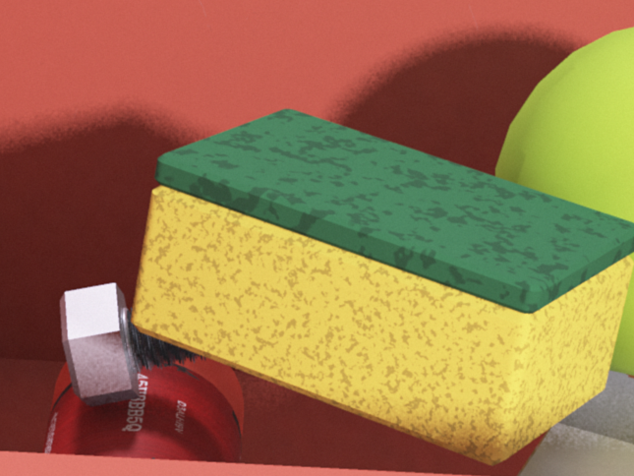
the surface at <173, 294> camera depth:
54.6 centimetres.
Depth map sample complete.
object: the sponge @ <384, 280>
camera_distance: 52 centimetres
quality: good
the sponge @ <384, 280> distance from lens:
52 centimetres.
